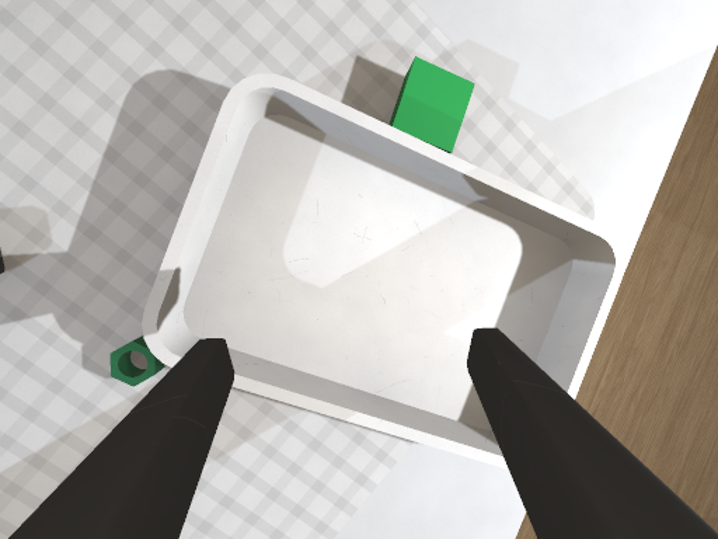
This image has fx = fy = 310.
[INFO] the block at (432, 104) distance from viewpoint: 152 millimetres
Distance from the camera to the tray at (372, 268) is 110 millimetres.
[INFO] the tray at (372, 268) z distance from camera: 110 millimetres
